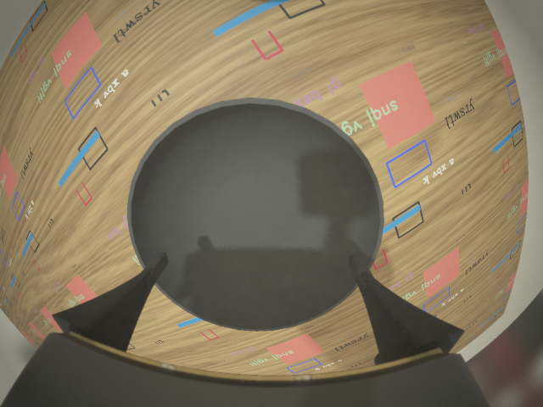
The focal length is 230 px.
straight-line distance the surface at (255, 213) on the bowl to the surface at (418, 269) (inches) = 7.6
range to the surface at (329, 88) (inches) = 5.8
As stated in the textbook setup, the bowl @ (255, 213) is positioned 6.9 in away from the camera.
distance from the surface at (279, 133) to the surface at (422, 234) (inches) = 6.9
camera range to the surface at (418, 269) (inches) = 8.2
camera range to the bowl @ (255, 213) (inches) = 6.9
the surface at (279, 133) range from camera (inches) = 5.5
